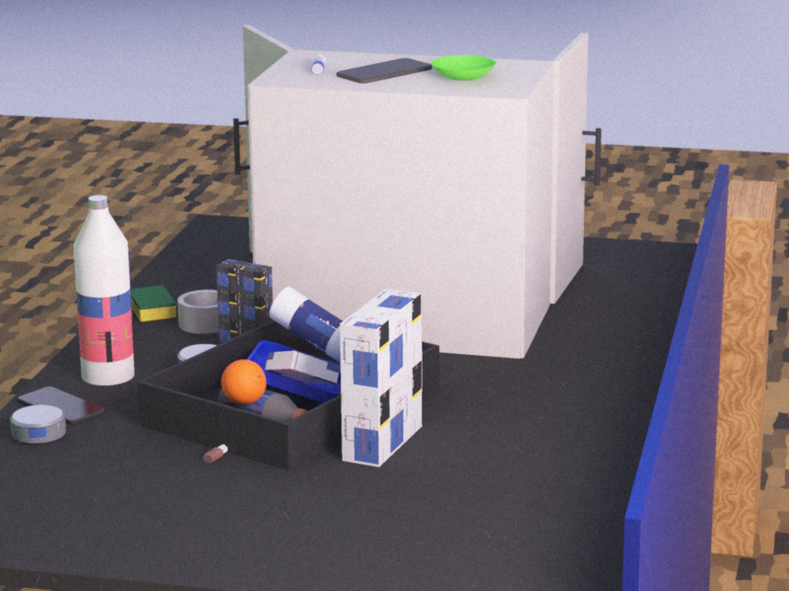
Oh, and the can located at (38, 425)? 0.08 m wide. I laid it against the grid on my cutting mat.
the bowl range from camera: 3.46 m.
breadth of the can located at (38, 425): 0.08 m.
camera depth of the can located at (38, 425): 3.12 m.
